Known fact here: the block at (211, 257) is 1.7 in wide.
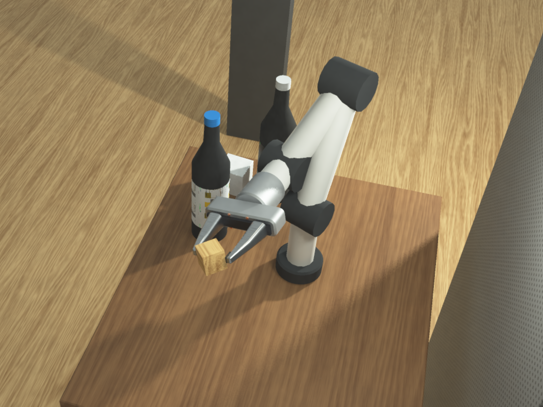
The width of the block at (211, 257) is 1.7 in.
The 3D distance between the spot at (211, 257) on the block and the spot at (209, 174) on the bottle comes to 12.6 in.
